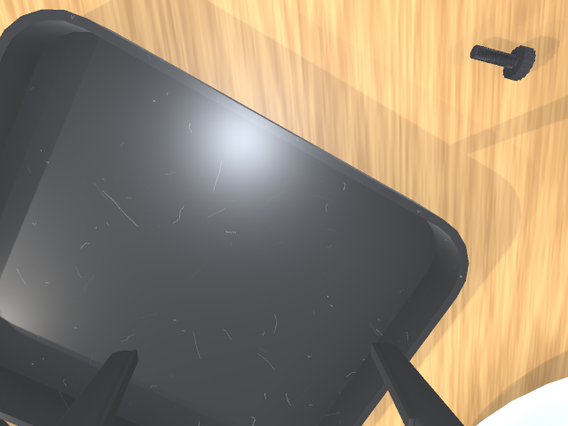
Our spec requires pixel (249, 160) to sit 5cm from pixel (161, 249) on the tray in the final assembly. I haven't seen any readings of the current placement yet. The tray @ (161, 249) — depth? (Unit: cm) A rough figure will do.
The z-distance from the camera to the tray @ (161, 249) is 20cm.
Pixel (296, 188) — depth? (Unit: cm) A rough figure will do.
The depth of pixel (296, 188) is 20cm.
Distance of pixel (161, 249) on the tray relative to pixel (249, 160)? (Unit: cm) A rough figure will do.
From pixel (161, 249) on the tray to pixel (249, 160) it is 7cm.
